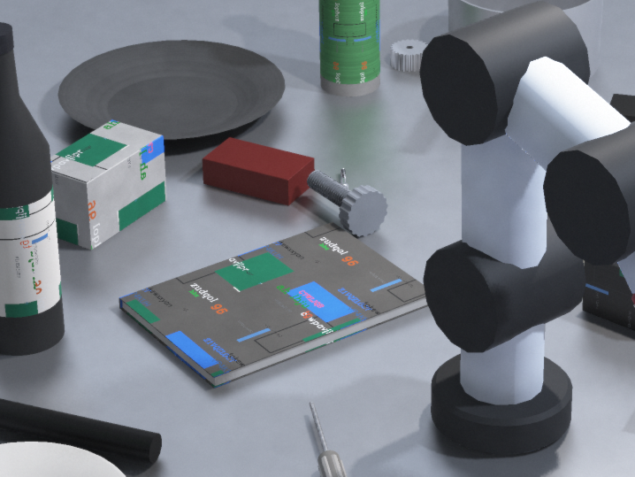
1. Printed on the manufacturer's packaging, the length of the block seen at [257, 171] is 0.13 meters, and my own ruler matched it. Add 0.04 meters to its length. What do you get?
That would be 0.17 meters.
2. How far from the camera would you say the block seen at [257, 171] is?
2.67 meters.
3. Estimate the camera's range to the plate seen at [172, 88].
The camera is 2.95 meters from the plate seen at [172, 88].
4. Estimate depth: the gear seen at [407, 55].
It's 2.97 meters away.
